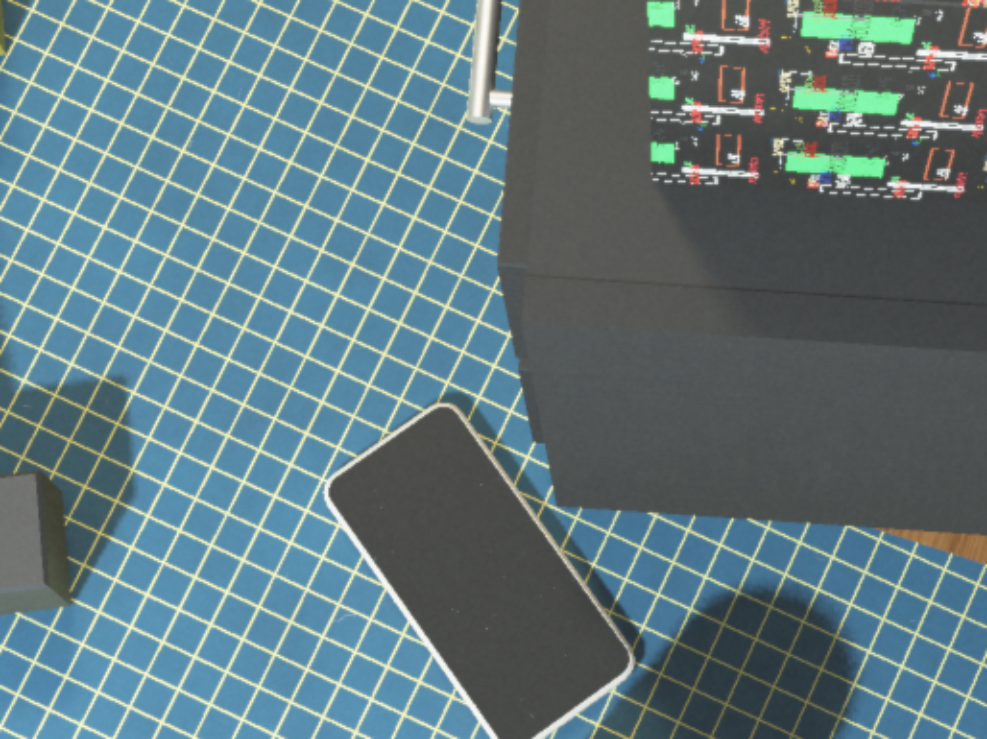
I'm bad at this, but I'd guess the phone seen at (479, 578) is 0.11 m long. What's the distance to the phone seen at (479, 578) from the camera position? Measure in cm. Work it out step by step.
Real span ≈ 14.7 cm
Edge pixels: (382, 439), (575, 712)
Span in the image = √((575 - 382)² + (712 - 439)²) = 334 px
Focal length ≈ 3260 px
Depth = focal length × real span / span in the image = 3260 × 14.7 / 334 = 143.5 cm
